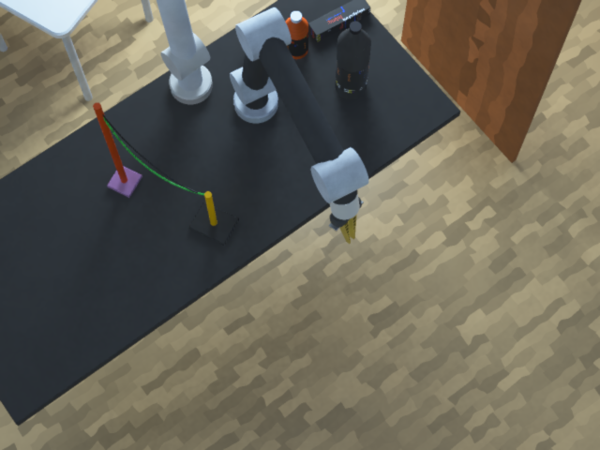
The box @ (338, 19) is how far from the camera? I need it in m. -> Approximately 3.17m.
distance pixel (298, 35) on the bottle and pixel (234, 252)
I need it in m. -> 0.62m
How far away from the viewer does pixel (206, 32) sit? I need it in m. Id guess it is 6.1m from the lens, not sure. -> Roughly 4.11m.
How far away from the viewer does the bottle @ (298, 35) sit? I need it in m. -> 3.05m or so.
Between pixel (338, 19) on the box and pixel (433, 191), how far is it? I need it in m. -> About 0.91m, straight-line.
